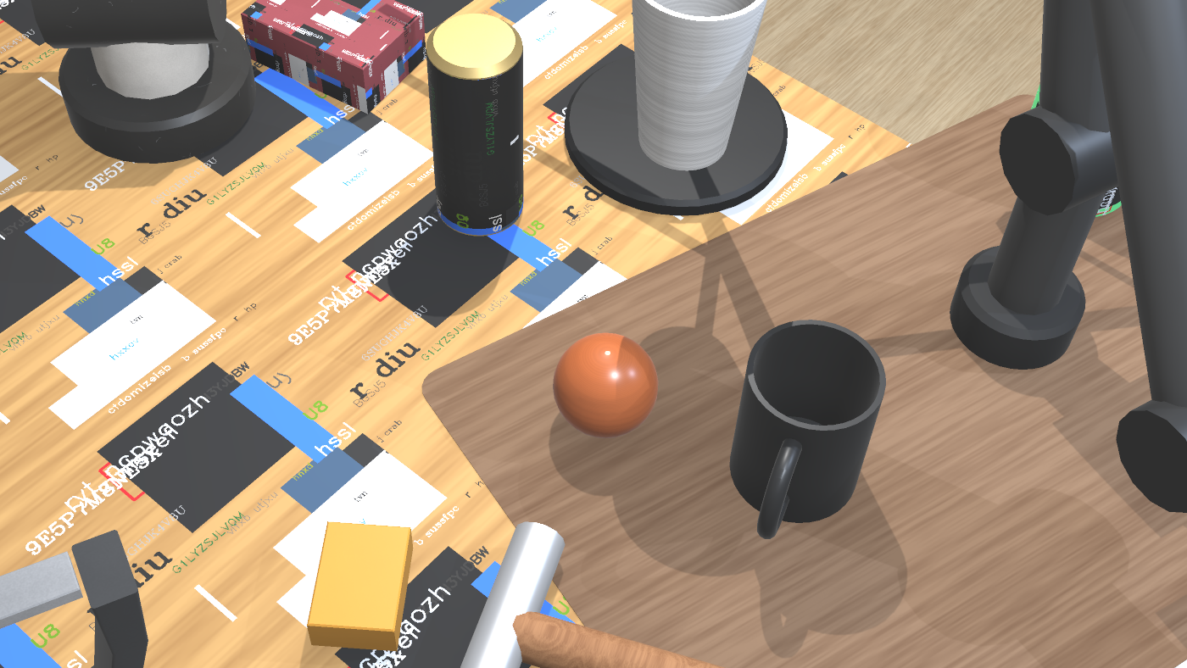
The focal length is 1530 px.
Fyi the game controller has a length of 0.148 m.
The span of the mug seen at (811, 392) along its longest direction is 0.107 m.
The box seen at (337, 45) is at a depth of 0.97 m.
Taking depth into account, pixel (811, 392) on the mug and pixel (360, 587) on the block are 0.261 m apart.
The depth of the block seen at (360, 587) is 0.75 m.
